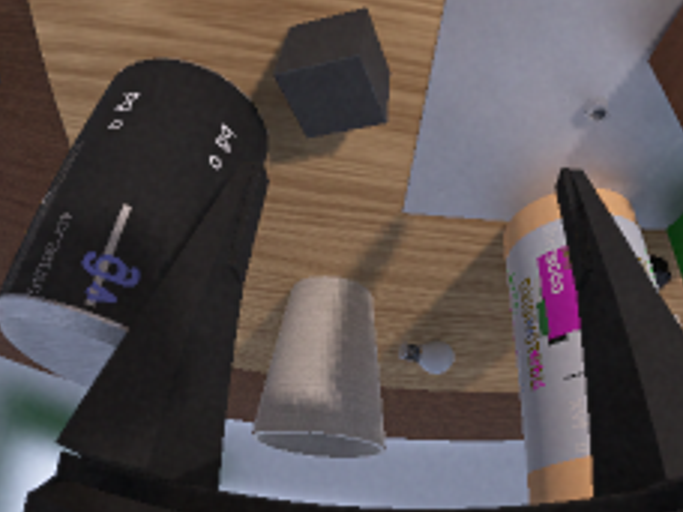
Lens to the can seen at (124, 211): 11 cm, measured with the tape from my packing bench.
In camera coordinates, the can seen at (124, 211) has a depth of 11 cm.
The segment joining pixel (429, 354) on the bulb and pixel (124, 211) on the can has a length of 20.5 cm.
